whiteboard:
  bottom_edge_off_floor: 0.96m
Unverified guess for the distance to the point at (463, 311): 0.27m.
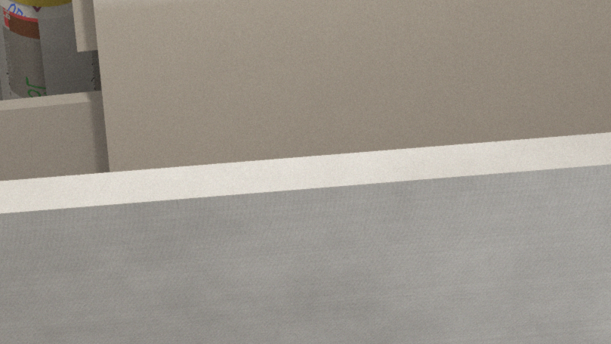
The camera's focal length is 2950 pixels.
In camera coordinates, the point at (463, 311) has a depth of 1.41m.
